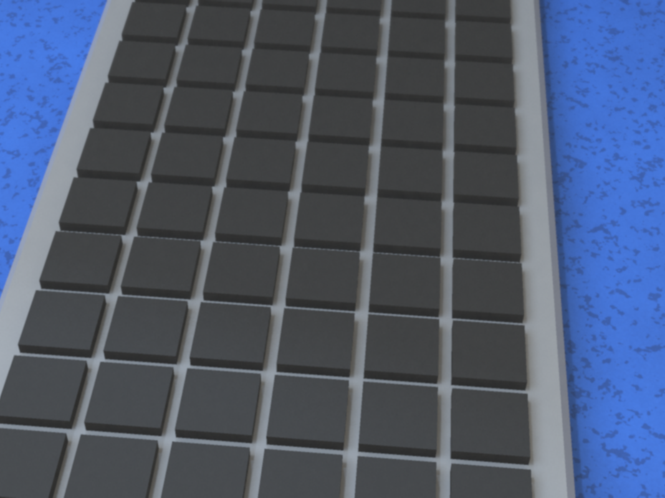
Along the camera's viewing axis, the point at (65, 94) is 35 cm out.
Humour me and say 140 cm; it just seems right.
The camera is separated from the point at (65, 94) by 35 cm.
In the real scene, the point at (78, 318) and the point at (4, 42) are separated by 13 cm, point to point.
